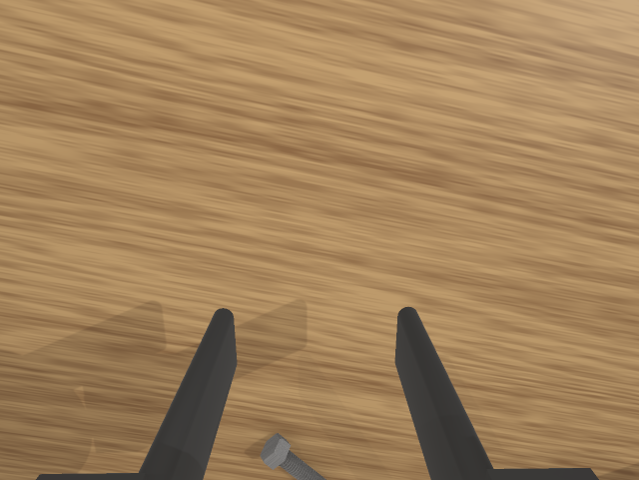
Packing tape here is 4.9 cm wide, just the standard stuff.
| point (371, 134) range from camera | 15.5 cm. |
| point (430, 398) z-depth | 9.5 cm. |
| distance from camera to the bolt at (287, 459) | 19.1 cm. |
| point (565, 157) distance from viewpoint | 15.9 cm. |
